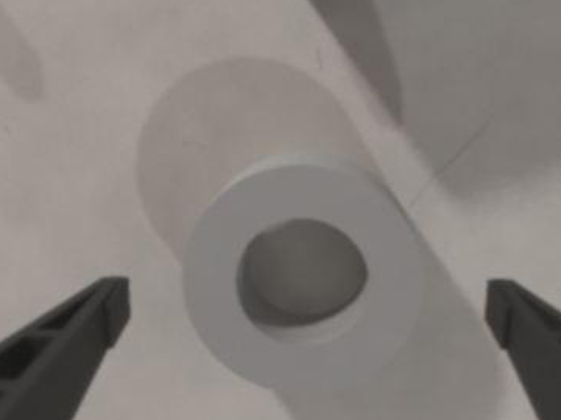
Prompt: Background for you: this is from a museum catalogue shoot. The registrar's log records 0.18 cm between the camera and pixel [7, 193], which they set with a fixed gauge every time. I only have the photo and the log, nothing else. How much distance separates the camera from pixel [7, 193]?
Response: It looks closer to 0.185 m, so I'd double-check that 0.18 cm.

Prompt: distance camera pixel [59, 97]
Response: 0.178 m

